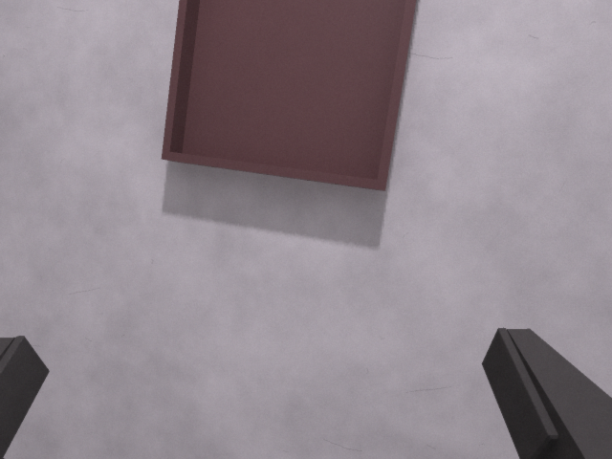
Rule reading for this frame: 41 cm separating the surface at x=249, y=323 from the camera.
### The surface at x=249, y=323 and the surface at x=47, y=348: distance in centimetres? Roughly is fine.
approximately 25 cm

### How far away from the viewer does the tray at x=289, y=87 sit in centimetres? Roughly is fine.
approximately 38 cm

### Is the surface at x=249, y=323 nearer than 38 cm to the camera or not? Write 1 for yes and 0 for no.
0

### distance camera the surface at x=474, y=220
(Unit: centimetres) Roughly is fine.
approximately 36 cm

